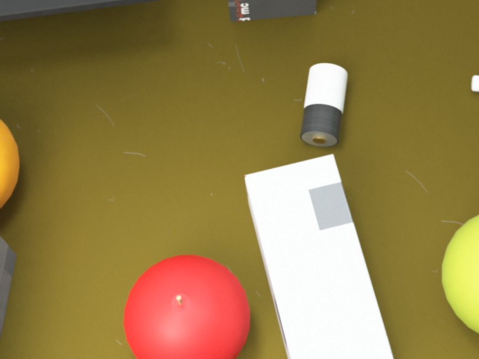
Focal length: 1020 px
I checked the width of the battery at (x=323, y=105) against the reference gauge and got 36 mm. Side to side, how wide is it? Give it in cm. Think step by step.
True size = 3.6 cm (your figure)
No estimate is needed, so the answer is 3.6 cm.
